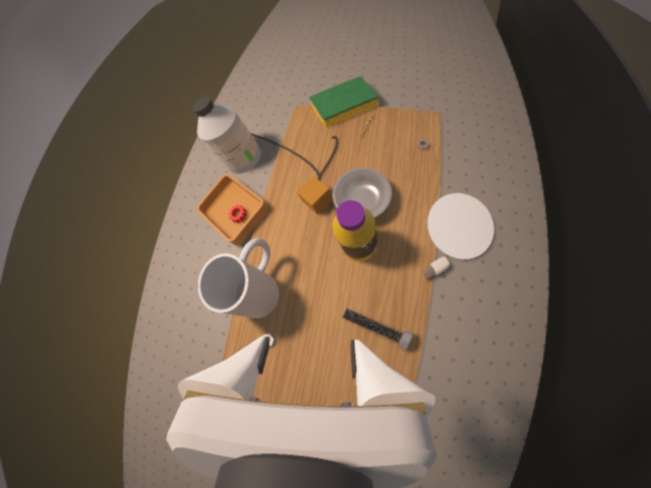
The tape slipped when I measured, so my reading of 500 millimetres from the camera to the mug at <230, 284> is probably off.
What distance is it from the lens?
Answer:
384 millimetres.
